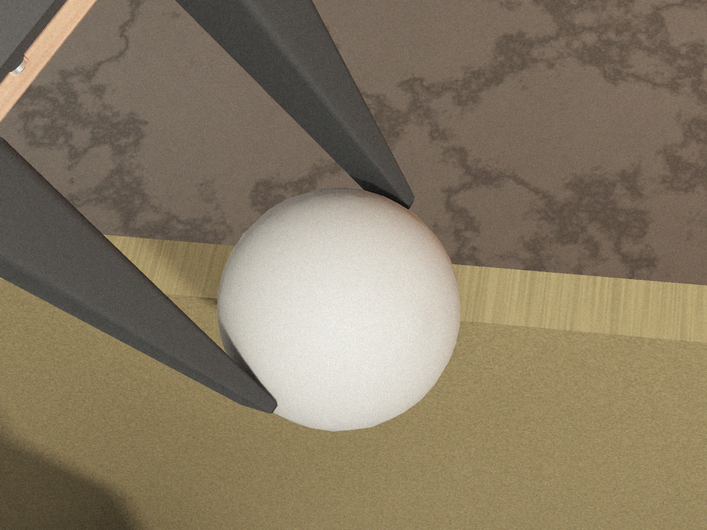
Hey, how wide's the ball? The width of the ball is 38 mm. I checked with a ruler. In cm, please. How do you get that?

True size = 3.8 cm (given)
So the width is 3.8 cm.
